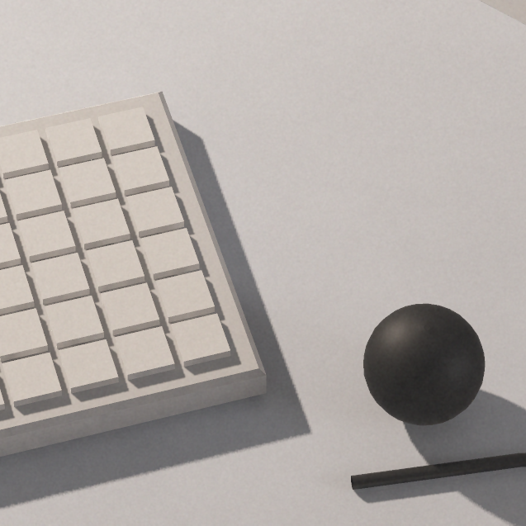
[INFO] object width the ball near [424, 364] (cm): 3.9
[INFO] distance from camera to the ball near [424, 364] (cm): 95
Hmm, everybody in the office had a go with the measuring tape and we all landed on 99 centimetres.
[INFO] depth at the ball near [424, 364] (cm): 99
